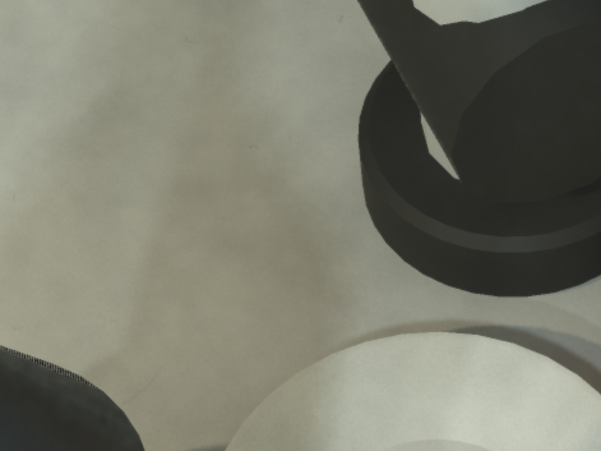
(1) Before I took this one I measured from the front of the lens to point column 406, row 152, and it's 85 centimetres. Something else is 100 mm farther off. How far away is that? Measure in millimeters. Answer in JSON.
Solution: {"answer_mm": 950}
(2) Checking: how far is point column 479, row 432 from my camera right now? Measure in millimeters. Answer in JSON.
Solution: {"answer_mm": 809}
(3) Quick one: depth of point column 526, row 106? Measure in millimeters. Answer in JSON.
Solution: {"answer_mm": 771}
